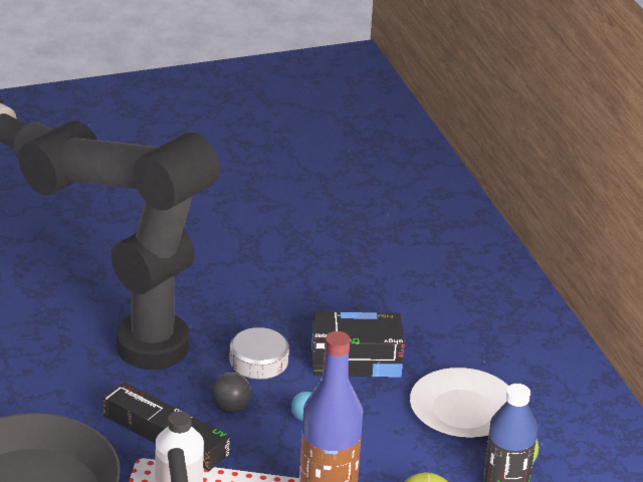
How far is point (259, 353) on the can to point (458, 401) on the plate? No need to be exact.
Around 0.3 m, point to point.

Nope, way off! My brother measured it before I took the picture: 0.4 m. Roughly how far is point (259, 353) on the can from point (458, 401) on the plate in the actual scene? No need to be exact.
According to the information above, 0.4 m.

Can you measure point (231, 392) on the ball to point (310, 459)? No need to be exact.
0.4 m

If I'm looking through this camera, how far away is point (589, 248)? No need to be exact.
That's 4.2 m.

